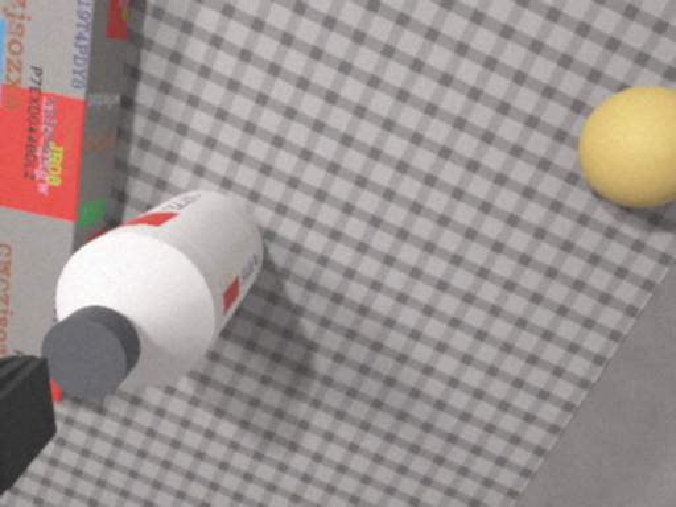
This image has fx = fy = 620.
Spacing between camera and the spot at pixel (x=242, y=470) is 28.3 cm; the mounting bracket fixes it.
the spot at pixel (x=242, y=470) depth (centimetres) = 28.3
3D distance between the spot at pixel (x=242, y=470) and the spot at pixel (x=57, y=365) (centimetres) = 14.9
